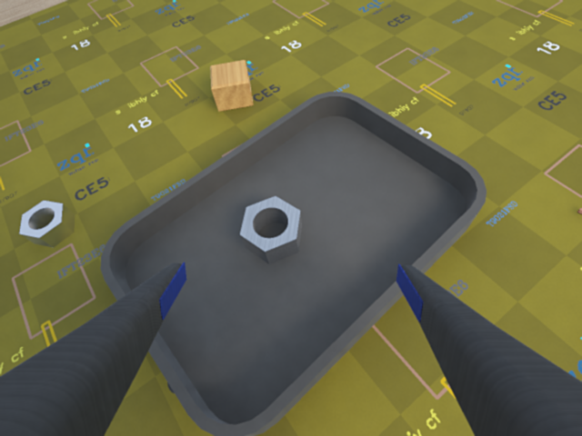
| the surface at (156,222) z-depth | 21.6 cm. |
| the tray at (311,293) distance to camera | 19.2 cm. |
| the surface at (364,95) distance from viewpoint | 27.8 cm. |
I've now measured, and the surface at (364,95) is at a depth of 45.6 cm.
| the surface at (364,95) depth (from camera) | 45.6 cm. |
